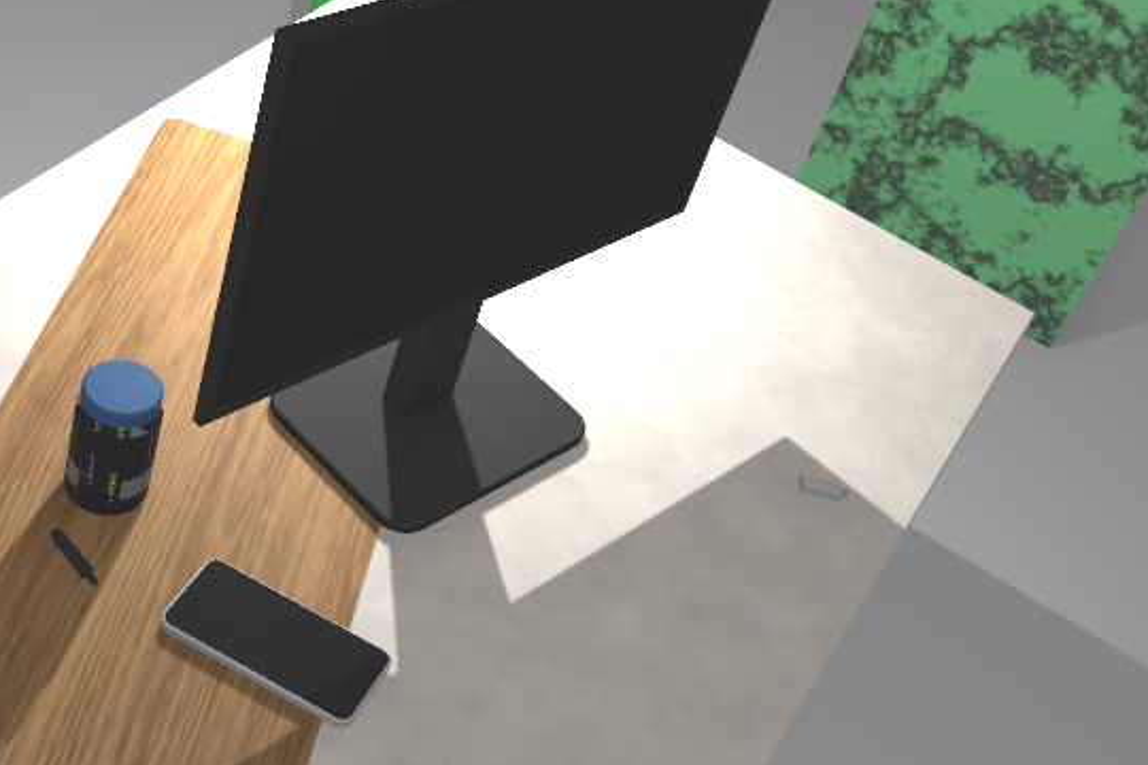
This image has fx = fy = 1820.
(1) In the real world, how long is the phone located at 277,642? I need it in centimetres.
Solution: about 15cm
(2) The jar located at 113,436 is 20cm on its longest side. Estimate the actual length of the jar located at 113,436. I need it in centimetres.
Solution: 20cm
